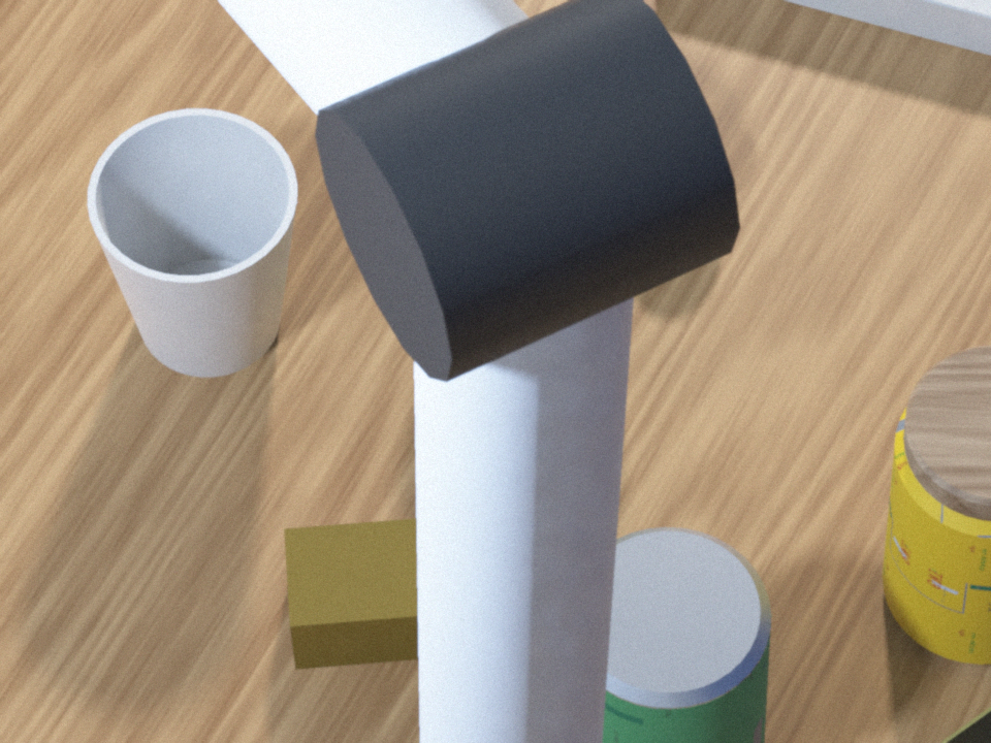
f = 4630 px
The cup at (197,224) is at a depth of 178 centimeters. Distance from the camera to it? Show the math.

Depth = 178.0 cm (as stated)
No estimate is needed, so the answer is 178.0 cm.
